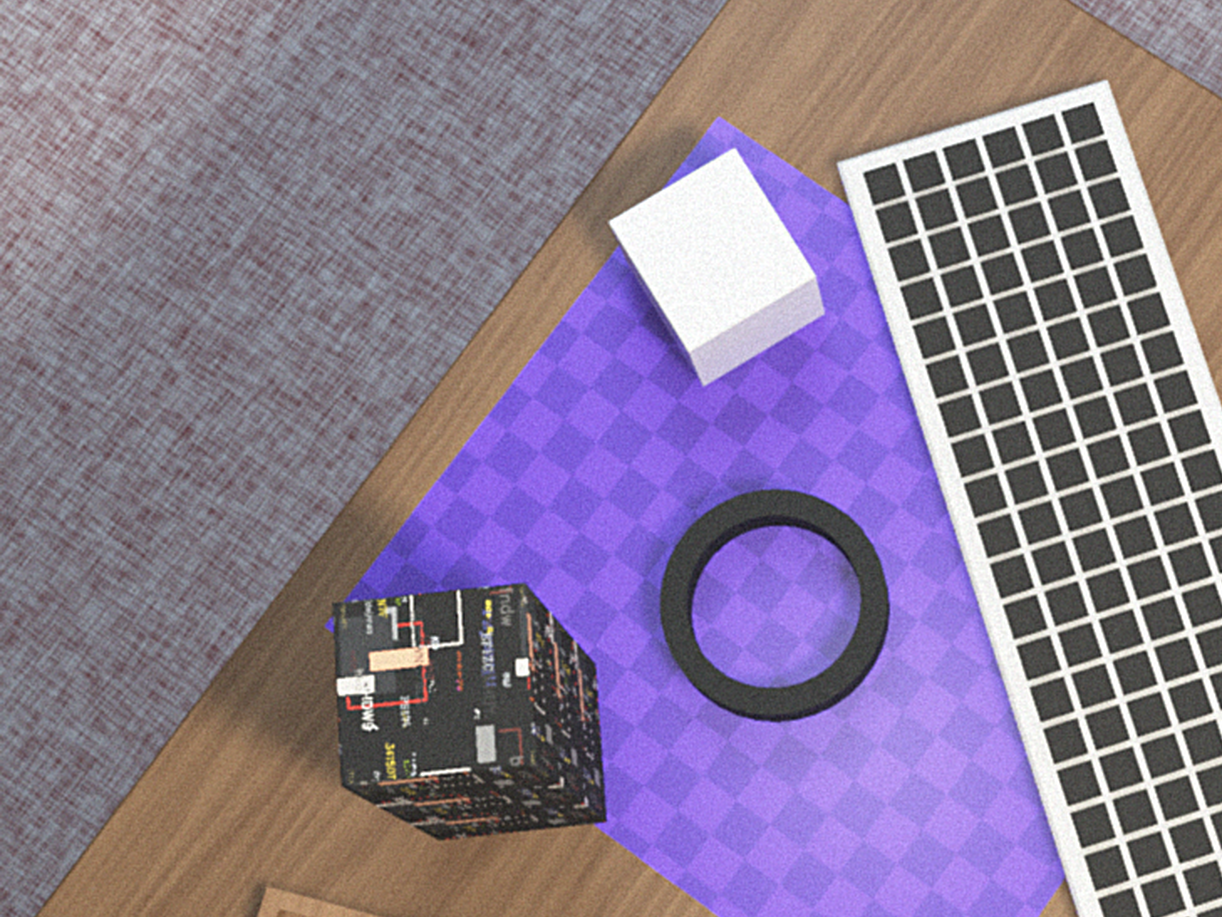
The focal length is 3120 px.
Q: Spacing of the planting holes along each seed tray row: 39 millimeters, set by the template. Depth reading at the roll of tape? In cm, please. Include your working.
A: Real size ≈ 9.9 cm
Edge pixels: (673, 656), (877, 554)
Size in pixels = √((877 − 673)² + (656 − 554)²) = 228 px
Depth = focal length × real size ÷ size in pixels = 3120 × 9.9 ÷ 228 = 135.5 cm
